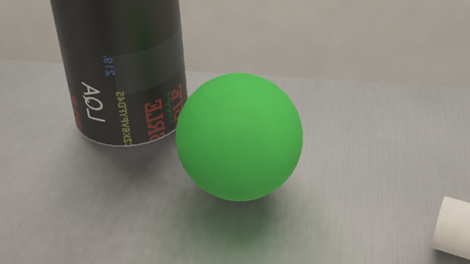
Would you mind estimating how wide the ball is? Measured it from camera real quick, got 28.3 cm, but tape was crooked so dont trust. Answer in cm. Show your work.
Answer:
Depth ≈ 30.7 cm
Endpoints: (194, 181), (284, 92)
Size in the image = √((284 − 194)² + (181 − 92)²) = 127 px
Focal length ≈ 610 px
Physical size = depth × size in the image / focal length = 30.7 × 127 / 610 = 6.4 cm
